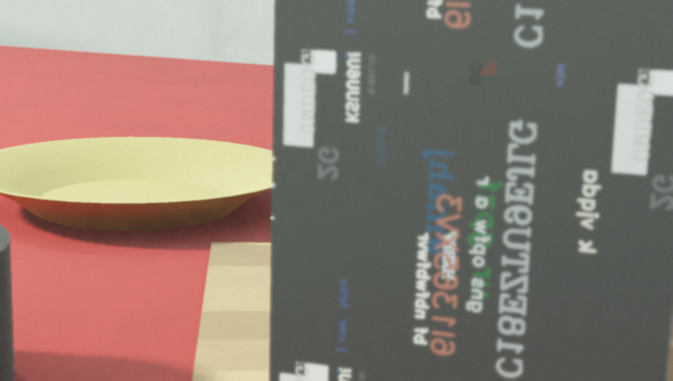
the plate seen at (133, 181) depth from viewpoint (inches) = 26
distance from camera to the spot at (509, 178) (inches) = 11
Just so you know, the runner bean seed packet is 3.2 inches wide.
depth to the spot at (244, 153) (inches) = 27
